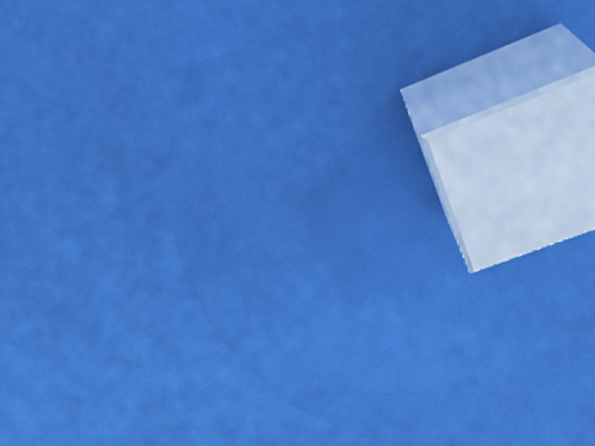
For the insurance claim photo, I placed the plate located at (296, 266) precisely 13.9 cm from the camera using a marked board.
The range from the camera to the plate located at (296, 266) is 13.9 cm.
